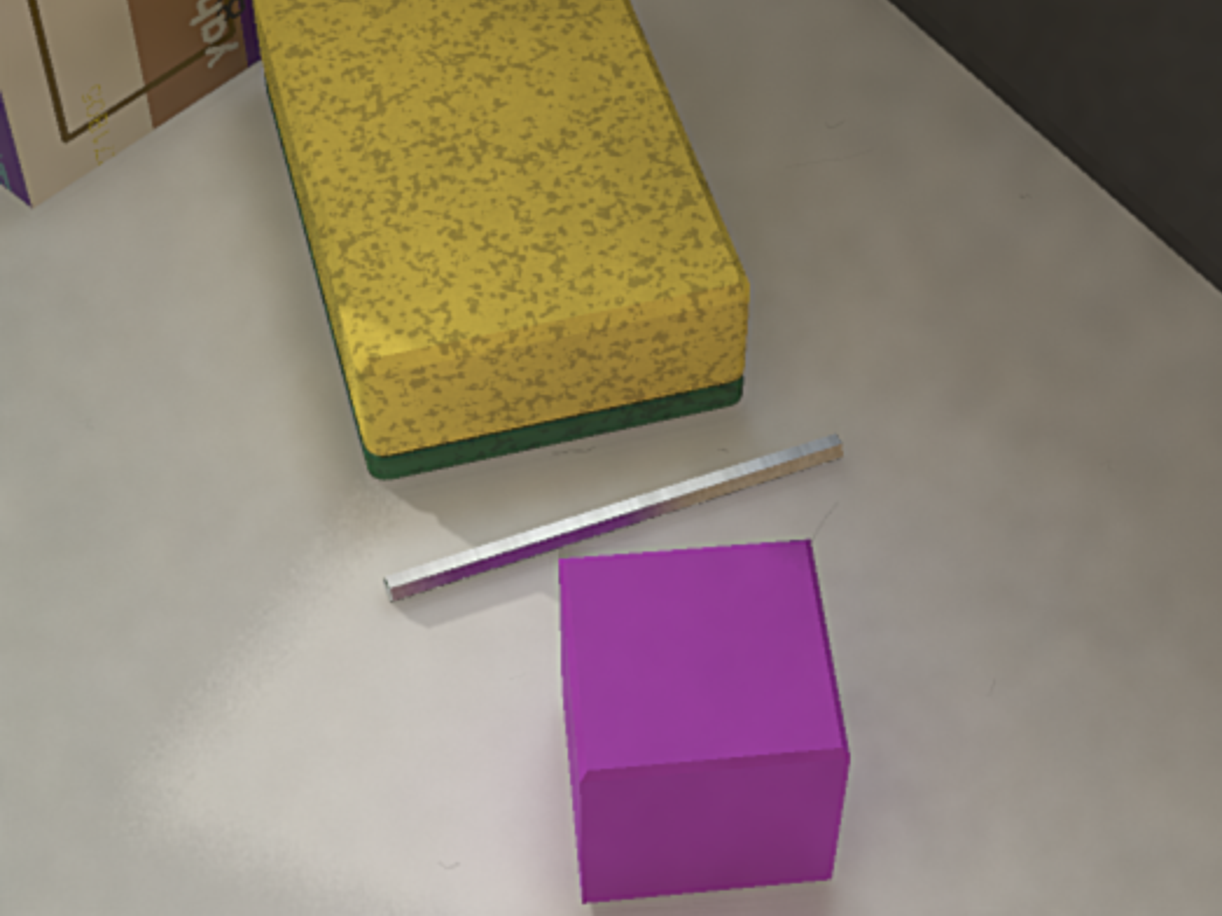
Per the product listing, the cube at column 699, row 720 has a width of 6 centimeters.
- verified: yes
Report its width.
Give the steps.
Actual size: about 6.0 cm (your figure)
So the width is 6.0 cm.
